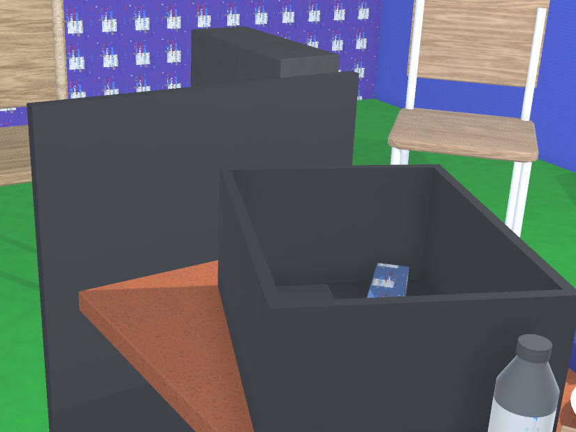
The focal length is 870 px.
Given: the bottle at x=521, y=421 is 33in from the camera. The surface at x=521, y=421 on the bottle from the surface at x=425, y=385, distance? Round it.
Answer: About 4in.
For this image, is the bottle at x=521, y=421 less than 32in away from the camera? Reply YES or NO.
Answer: NO.
